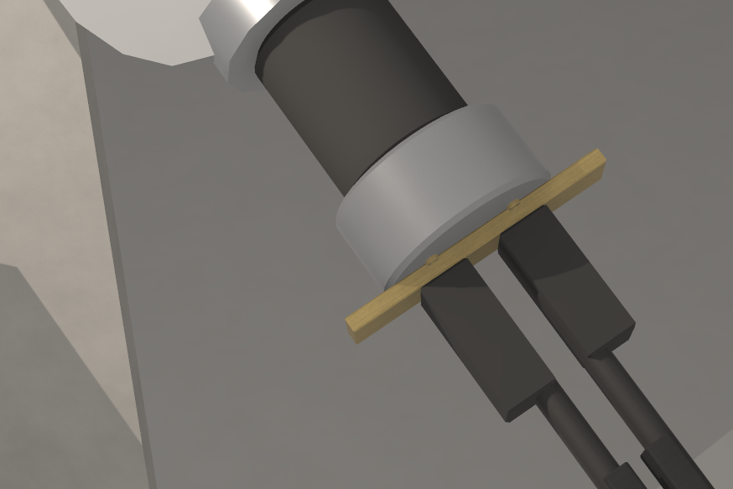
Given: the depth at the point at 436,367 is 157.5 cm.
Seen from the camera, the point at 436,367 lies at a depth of 157.5 cm.
